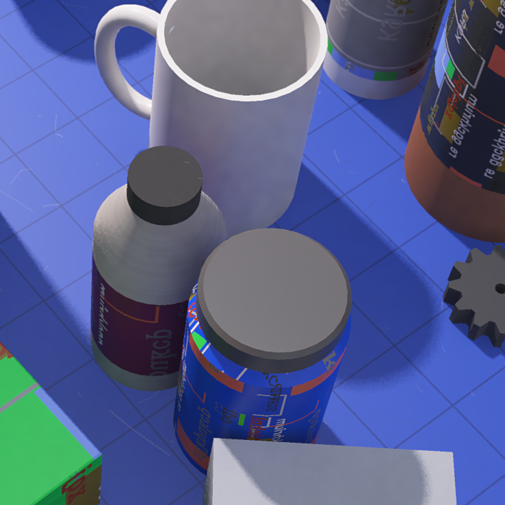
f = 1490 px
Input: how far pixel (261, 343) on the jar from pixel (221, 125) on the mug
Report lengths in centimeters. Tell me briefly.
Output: Roughly 13.3 cm in a straight line.
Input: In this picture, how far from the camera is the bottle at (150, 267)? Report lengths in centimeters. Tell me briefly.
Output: About 60.9 cm.
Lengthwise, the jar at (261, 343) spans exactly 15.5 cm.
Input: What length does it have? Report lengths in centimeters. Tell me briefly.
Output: 15.5 cm, as you mentioned.
